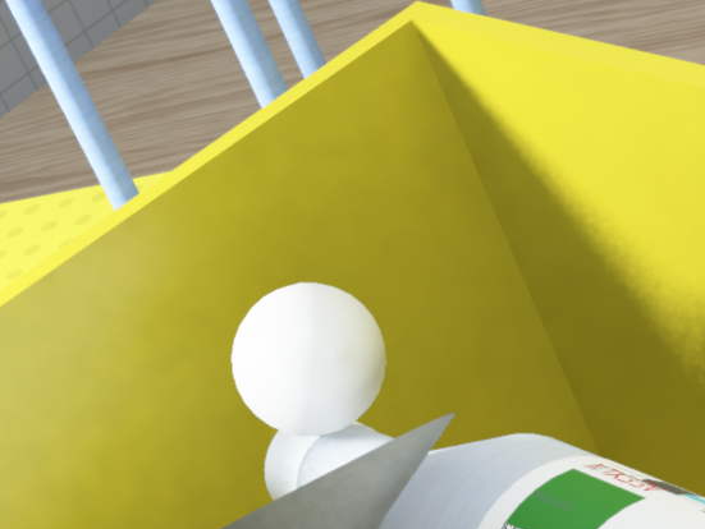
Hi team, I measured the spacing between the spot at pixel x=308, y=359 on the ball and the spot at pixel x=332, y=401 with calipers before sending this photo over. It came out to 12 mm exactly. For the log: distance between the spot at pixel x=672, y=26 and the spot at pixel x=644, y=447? around 2021 mm
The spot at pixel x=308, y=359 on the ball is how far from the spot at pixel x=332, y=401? 12 mm
